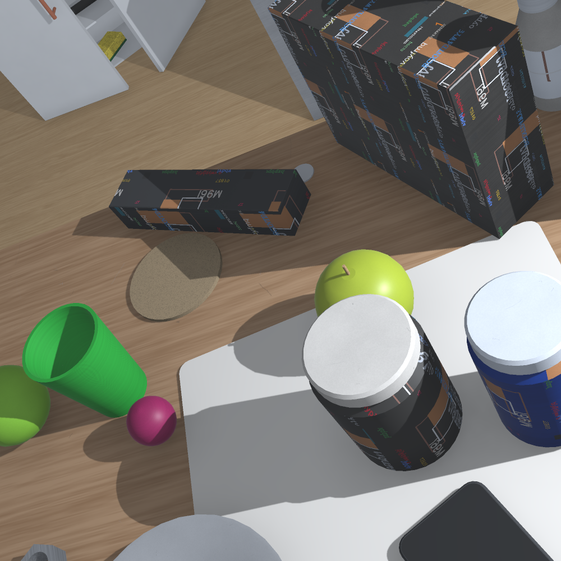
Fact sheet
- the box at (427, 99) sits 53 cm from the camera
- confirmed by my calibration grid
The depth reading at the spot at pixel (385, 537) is 52.4 cm.
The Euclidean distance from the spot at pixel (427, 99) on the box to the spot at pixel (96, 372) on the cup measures 32.4 cm.
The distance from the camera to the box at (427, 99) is 53 cm.
